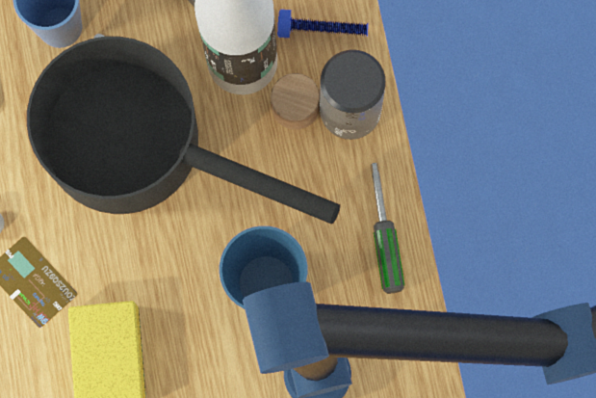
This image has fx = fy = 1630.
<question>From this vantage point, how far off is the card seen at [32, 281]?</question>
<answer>Roughly 1.72 meters</answer>
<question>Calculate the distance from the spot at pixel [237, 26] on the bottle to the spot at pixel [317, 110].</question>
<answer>Roughly 0.2 meters</answer>
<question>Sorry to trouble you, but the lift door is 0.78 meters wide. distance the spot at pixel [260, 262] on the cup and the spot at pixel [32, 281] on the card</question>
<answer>Roughly 0.24 meters</answer>
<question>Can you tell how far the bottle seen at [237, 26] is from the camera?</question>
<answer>Roughly 1.56 meters</answer>
